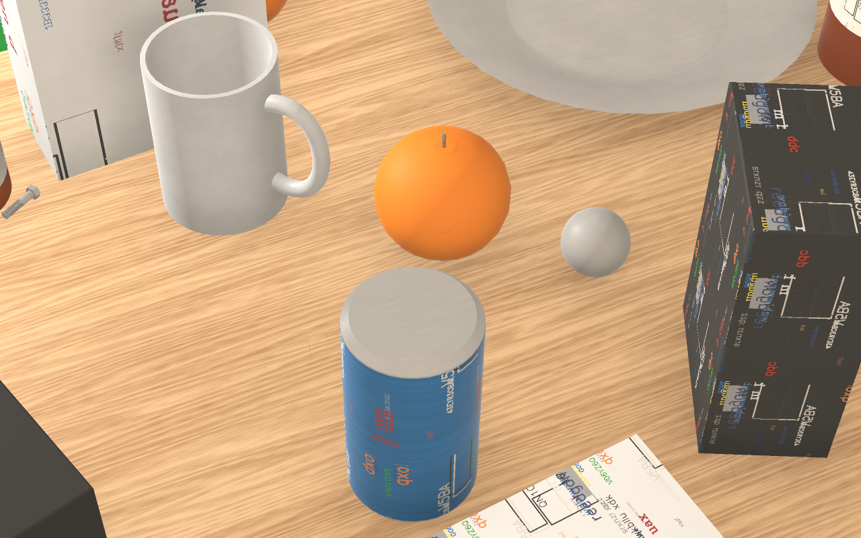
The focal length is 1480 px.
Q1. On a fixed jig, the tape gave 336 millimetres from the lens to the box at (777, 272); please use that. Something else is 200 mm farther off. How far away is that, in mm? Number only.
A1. 536

